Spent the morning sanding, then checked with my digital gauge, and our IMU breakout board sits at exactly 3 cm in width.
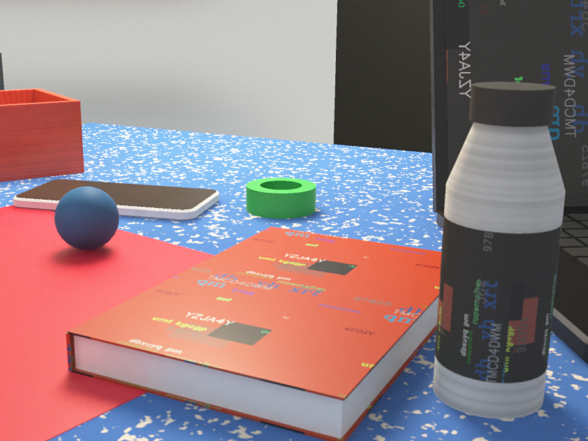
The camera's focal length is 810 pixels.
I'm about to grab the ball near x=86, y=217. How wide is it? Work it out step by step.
Distance ≈ 49.7 cm
Edges: (58, 232), (115, 203)
Size in pixels = √((115 − 58)² + (232 − 203)²) = 64 px
Physical size = distance × size in pixels ÷ focal length = 49.7 × 64 ÷ 810 = 3.9 cm
